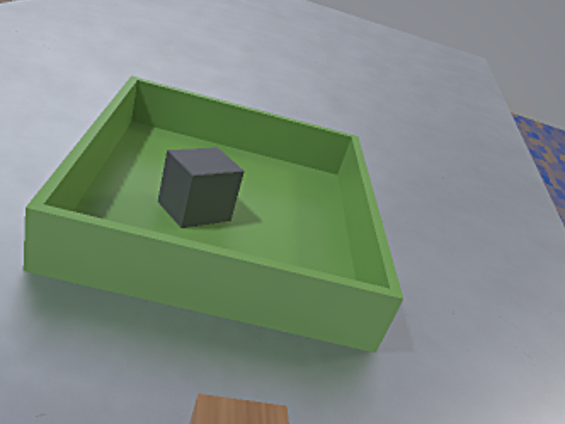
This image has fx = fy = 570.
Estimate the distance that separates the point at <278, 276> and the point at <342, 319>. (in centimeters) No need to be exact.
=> 4 centimetres
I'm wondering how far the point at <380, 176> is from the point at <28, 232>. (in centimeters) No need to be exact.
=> 31 centimetres
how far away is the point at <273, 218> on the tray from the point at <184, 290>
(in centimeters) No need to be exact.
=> 11 centimetres
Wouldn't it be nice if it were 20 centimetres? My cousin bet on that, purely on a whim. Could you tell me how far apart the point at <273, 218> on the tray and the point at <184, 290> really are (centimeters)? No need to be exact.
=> 11 centimetres
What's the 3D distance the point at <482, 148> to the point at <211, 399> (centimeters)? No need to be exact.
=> 51 centimetres
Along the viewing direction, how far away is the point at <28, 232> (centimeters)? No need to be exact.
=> 25 centimetres
